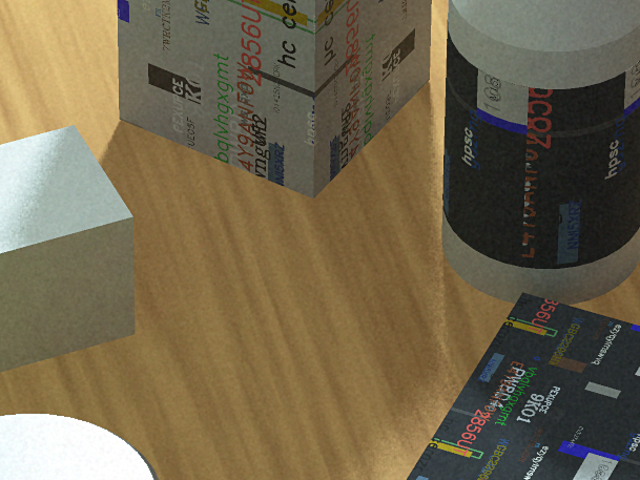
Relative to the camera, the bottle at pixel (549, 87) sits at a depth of 1.83 metres.
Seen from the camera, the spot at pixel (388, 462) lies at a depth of 1.84 metres.
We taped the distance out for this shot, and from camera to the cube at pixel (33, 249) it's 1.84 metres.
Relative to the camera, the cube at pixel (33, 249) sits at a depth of 1.84 metres.
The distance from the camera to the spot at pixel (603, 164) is 1.86 metres.
